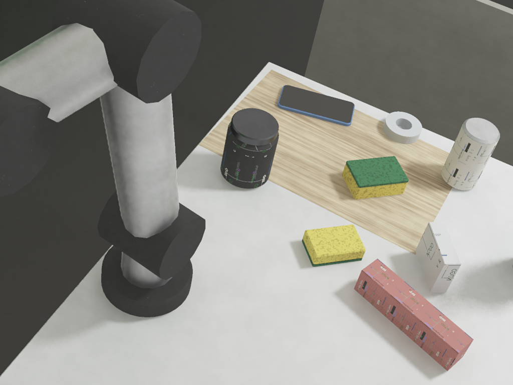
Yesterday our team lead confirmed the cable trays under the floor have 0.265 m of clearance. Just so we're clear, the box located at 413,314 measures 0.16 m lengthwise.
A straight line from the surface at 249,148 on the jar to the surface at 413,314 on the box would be 0.306 m long.
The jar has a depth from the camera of 1.091 m.
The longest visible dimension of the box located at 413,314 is 0.16 m.
